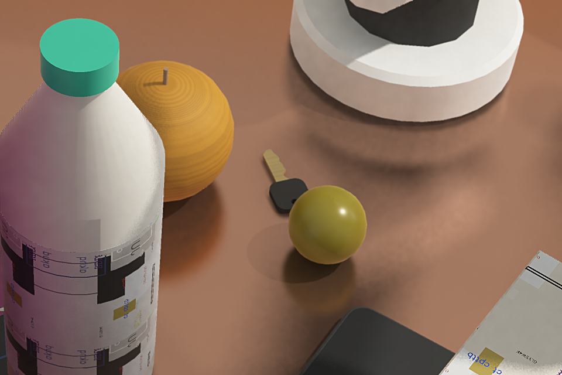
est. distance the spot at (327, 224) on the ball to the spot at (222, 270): 0.06m
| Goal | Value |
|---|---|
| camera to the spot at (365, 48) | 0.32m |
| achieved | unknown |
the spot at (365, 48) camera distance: 0.85m
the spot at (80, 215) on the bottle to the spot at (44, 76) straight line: 0.06m
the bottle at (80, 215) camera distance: 0.61m
